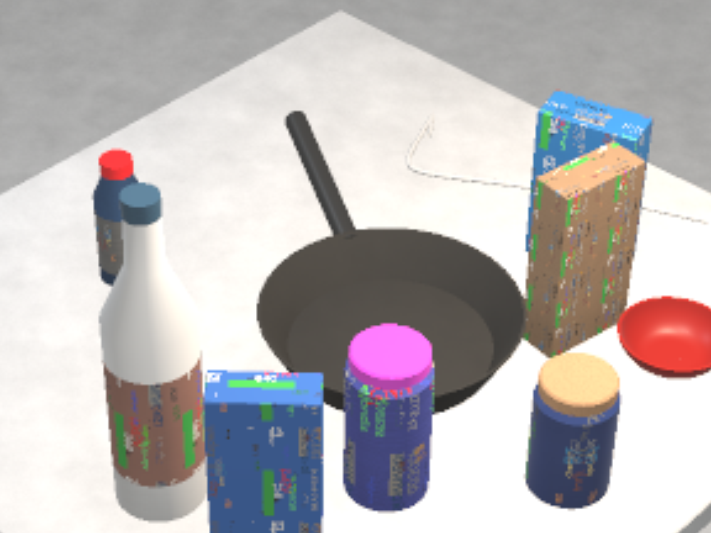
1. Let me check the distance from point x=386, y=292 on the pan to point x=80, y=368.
My estimate is 0.29 m.
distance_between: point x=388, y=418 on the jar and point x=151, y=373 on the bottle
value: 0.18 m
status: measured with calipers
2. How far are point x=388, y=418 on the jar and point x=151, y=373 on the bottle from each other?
Straight line: 0.18 m.
